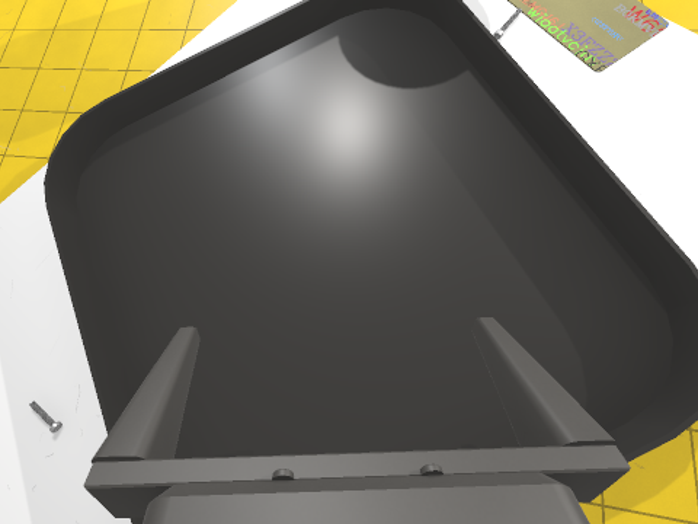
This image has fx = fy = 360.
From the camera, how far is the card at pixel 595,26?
Approximately 23.5 centimeters.
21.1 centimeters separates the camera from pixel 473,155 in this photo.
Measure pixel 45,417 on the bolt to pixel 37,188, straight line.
Approximately 14.6 centimeters.
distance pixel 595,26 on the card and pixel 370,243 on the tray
Approximately 19.4 centimeters.
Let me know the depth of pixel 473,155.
21.1 centimeters.
